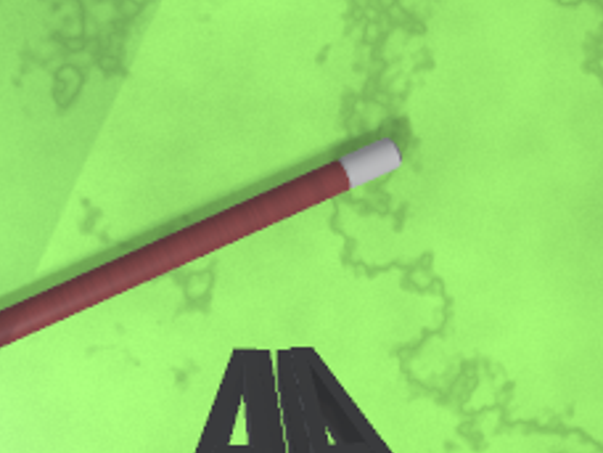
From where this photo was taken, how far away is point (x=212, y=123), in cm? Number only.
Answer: 18
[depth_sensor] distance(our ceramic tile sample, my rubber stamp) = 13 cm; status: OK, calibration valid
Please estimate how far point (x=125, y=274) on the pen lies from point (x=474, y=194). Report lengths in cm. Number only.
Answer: 9
